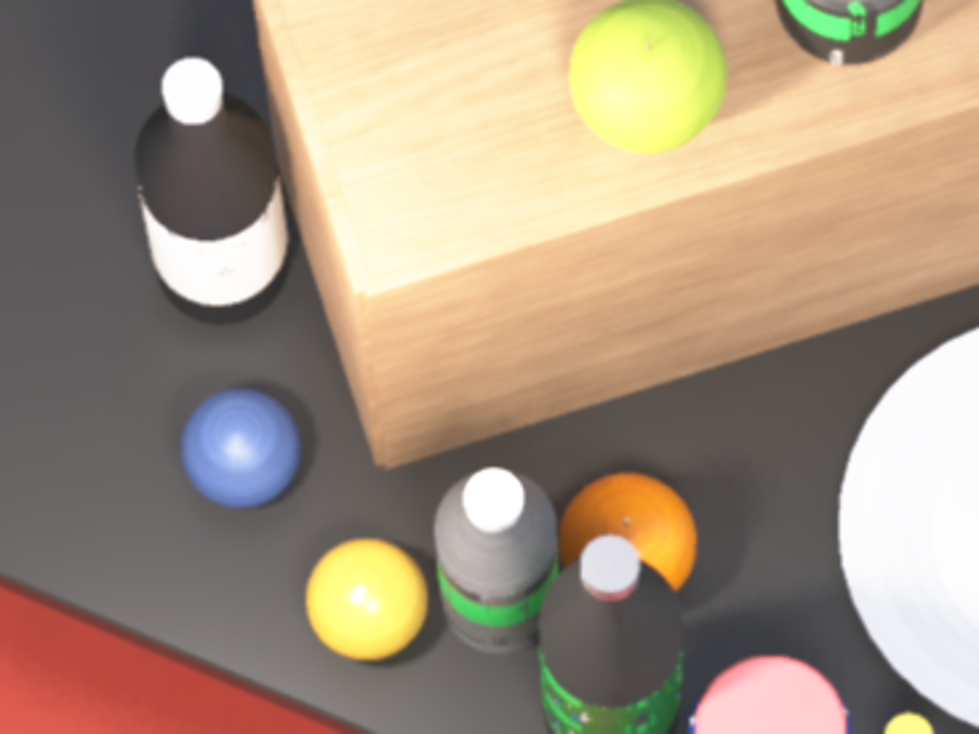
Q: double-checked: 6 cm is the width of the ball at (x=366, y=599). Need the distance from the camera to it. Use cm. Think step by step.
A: True span: about 6.0 cm (from the question)
Edges: (308, 599), (425, 599)
Span in the image = 425 - 308 = 117 px
Focal length: about 7100 px
Distance from the camera = focal length * true span / span in the image = 7100 * 6.0 / 117 = 364.1 cm
